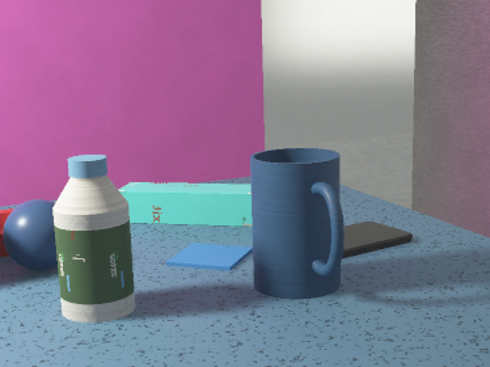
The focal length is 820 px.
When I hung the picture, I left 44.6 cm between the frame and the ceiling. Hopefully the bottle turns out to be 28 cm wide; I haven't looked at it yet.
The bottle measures 5.7 cm across.
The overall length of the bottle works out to 13 cm.
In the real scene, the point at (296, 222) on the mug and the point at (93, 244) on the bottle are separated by 16.1 cm, point to point.
